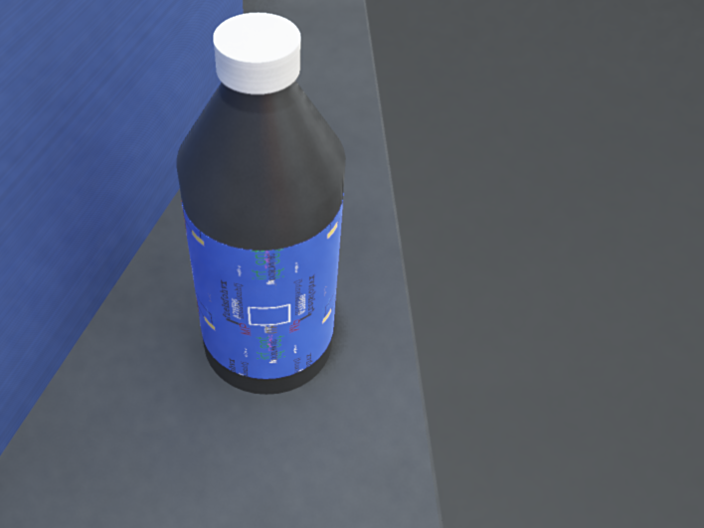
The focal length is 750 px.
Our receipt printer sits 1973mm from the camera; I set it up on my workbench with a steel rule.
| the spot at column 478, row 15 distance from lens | 2114mm |
